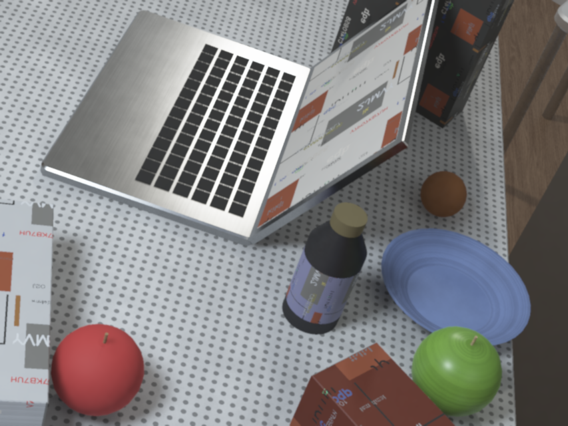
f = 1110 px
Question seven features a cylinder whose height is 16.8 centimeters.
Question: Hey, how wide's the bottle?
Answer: Around 5.3 centimeters, I'd say.

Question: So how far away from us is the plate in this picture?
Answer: Roughly 111.2 centimeters from the viewpoint.

